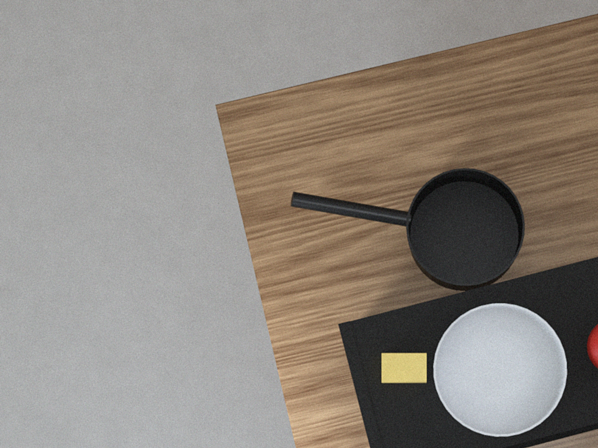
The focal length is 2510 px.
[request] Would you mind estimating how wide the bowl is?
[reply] 0.6 feet
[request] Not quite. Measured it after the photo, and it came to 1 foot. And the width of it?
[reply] 1 foot
